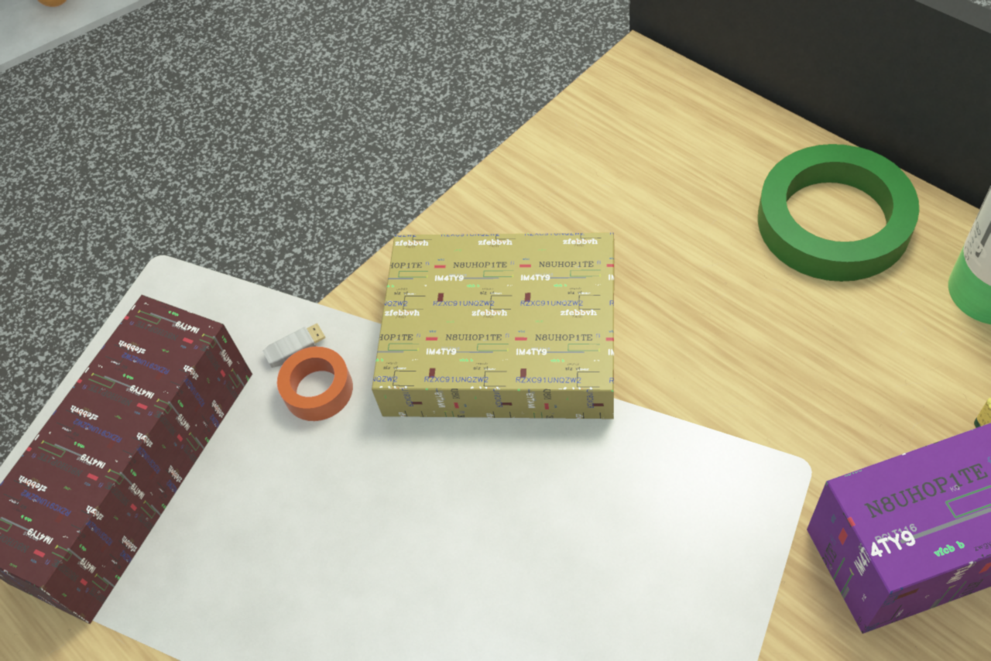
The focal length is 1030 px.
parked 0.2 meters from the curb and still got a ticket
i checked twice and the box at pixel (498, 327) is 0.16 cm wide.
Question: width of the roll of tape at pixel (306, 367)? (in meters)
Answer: 0.05 meters

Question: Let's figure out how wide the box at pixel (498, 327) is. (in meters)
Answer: I think there's been a mix-up: it looks like 0.16 meters, not 0.16 cm.

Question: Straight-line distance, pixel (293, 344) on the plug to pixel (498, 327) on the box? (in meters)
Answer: 0.157 meters

